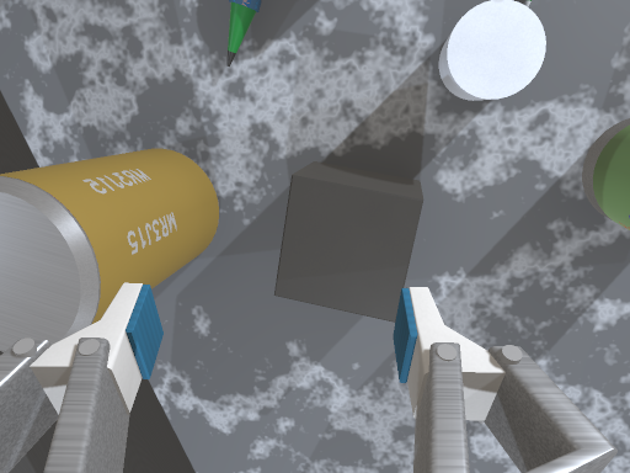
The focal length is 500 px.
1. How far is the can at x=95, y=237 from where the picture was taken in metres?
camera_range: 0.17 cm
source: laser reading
0.17 cm can't be right. It looks like about 0.17 m.
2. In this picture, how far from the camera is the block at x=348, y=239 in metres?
0.21 m.
